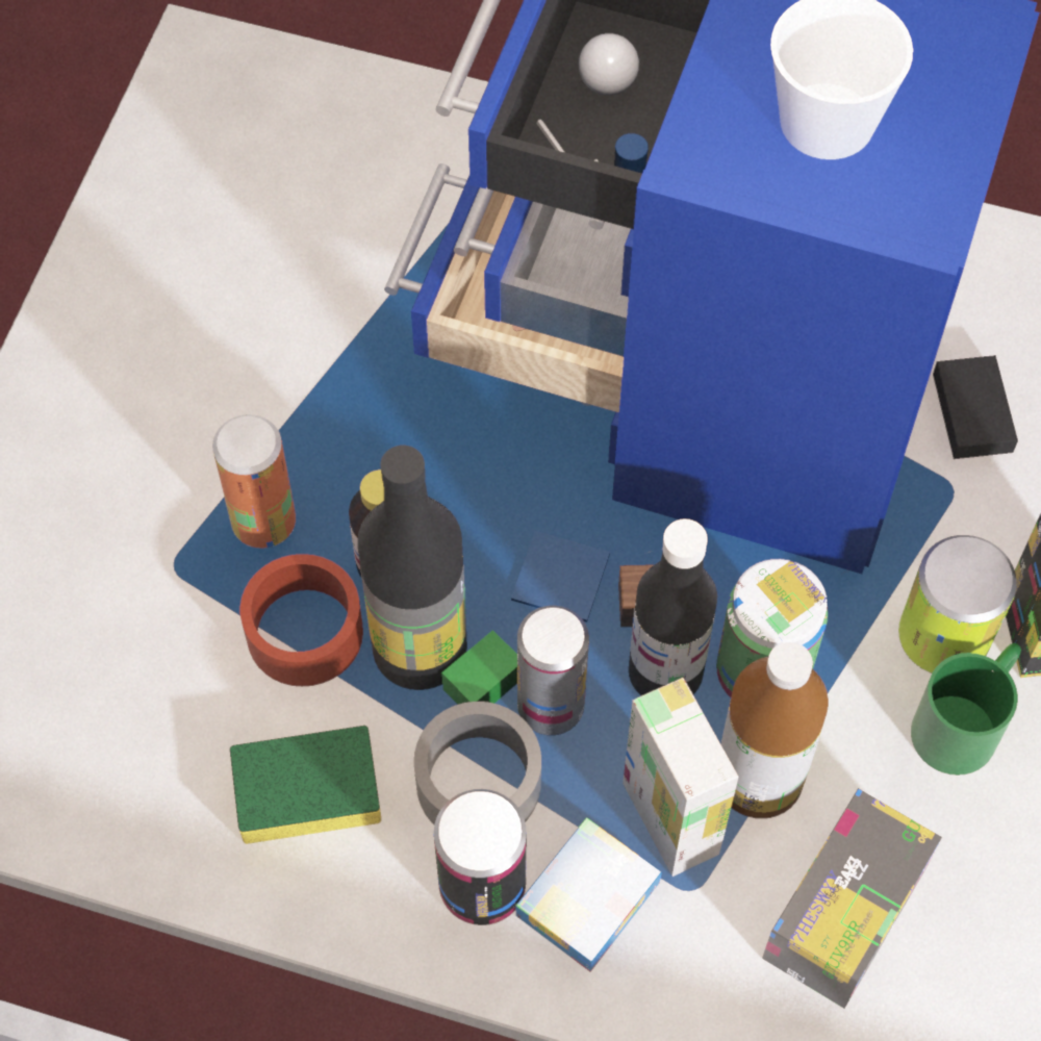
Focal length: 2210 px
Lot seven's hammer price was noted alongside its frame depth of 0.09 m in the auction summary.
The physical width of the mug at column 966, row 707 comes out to 0.07 m.
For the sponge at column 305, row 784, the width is 0.08 m.
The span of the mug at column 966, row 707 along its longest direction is 0.1 m.
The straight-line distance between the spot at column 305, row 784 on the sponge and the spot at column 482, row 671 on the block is 0.16 m.
